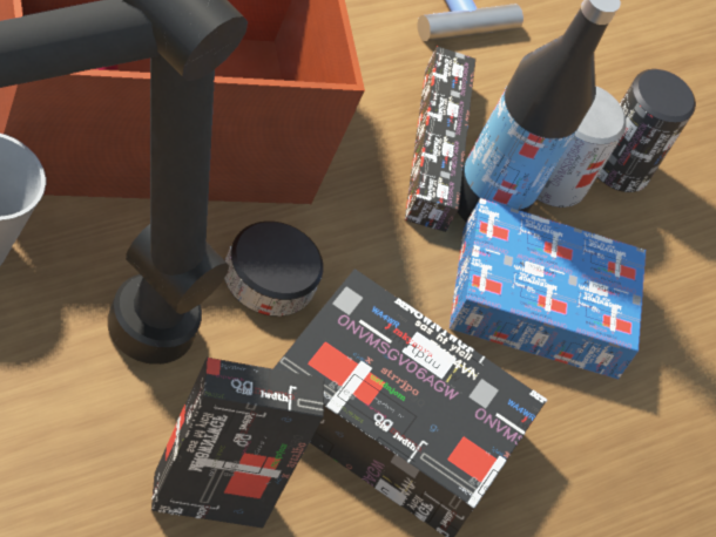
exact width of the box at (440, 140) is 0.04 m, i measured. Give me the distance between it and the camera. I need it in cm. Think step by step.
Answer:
Real size = 4.0 cm (given)
Edges: (417, 136), (464, 142)
Size in pixels = √((464 − 417)² + (142 − 136)²) = 47 px
Focal length ≈ 2260 px
Distance = focal length × real size ÷ size in pixels = 2260 × 4.0 ÷ 47 = 192.3 cm
